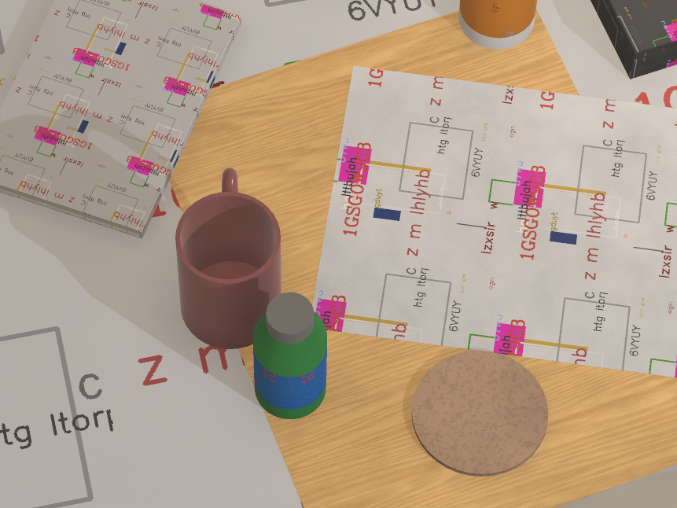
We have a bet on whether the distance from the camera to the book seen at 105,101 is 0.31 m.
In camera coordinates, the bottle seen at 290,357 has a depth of 1.79 m.
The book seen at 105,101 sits 1.96 m from the camera.
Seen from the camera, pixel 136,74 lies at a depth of 1.98 m.
